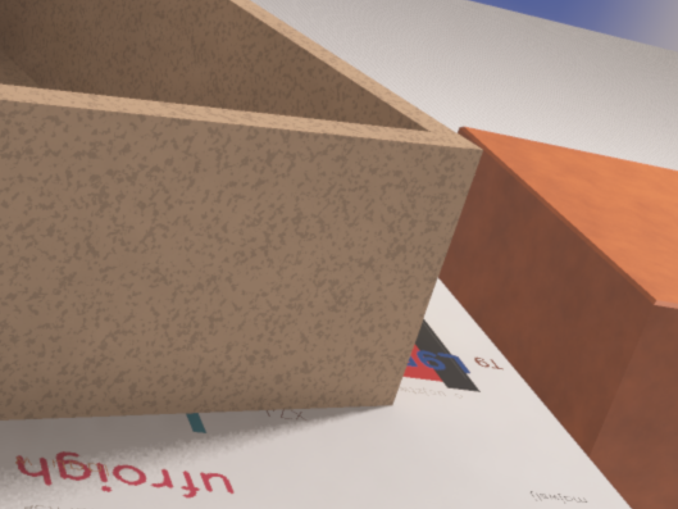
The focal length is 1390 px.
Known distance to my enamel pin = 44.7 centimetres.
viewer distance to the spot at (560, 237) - 161.5 centimetres
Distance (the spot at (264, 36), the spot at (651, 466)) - 120.6 centimetres
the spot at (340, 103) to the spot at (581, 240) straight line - 122 centimetres
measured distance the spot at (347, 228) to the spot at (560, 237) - 130 centimetres
